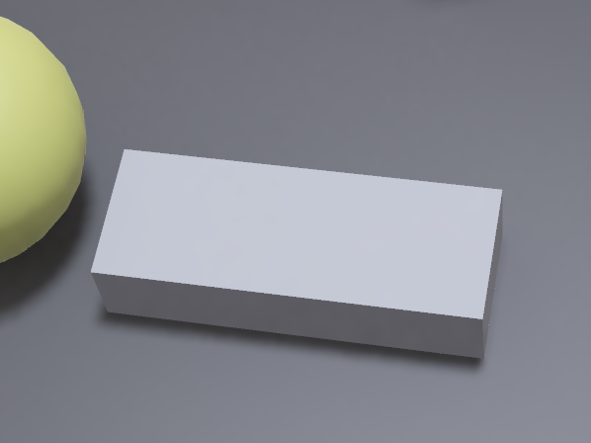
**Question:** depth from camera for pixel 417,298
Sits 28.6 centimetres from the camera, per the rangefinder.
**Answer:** 28.6 centimetres

